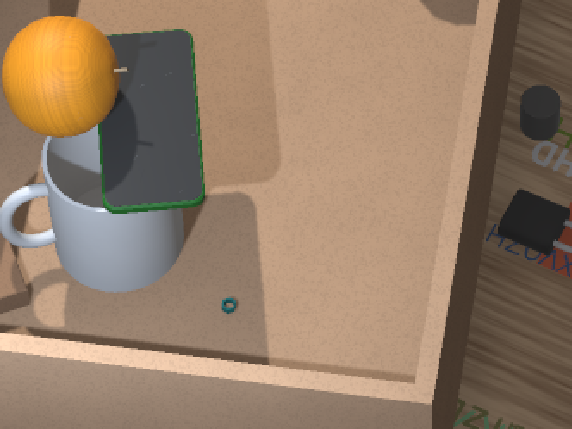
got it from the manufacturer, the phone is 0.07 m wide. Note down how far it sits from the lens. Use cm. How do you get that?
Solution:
Physical span ≈ 7.0 cm (from the question)
Edge pixels: (98, 125), (199, 117)
Span in pixels = √((199 − 98)² + (125 − 117)²) = 101 px
Focal length ≈ 3710 px
Distance = focal length × physical span ÷ span in pixels = 3710 × 7.0 ÷ 101 = 257.1 cm
